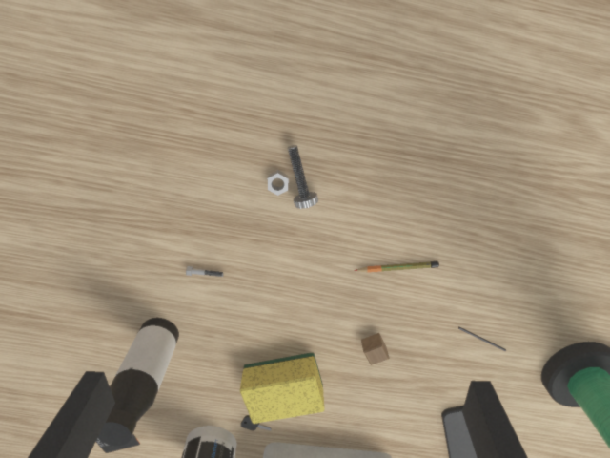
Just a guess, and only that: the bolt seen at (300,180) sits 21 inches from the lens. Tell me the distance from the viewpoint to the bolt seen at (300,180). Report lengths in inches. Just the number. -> 15.2
